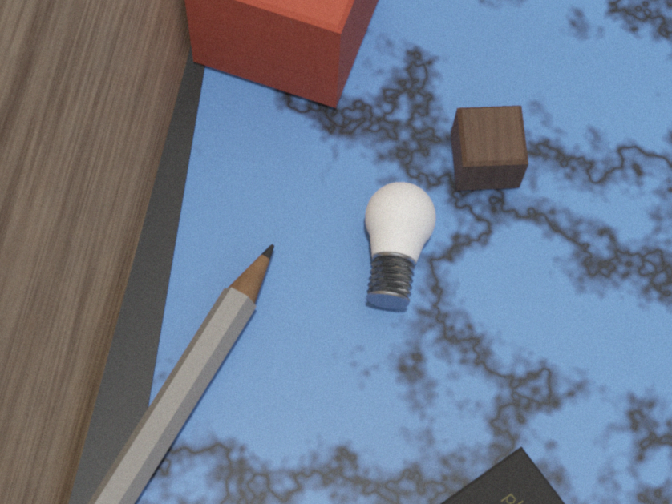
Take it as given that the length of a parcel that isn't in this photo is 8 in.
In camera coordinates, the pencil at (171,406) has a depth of 13 in.
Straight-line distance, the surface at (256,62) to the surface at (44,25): 5 in.
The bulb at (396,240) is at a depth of 14 in.
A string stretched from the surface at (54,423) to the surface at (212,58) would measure 5 in.
